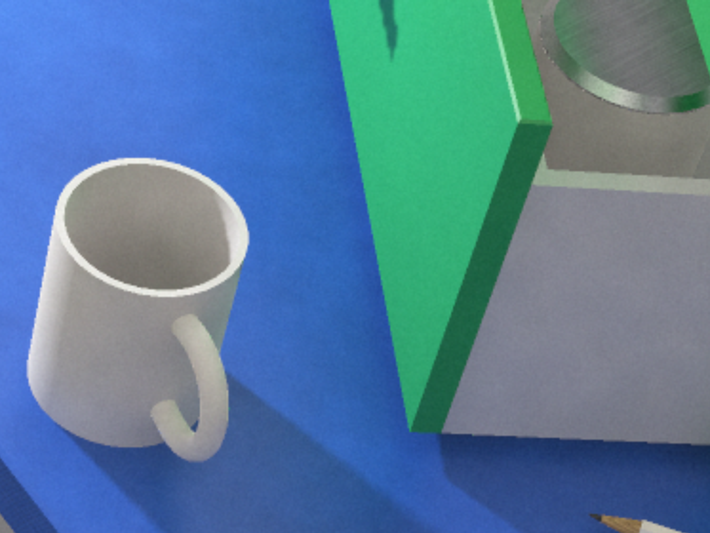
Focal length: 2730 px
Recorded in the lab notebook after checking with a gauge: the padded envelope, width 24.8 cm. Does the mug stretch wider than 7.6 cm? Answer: no
